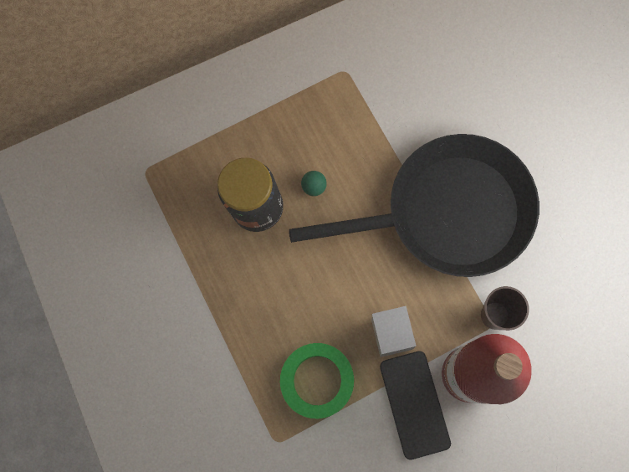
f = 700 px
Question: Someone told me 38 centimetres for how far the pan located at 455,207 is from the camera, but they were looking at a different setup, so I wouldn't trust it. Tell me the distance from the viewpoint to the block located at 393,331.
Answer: Roughly 103.9 centimetres from the viewpoint.

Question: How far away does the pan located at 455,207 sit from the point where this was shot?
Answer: It's roughly 115.6 centimetres from the lens.

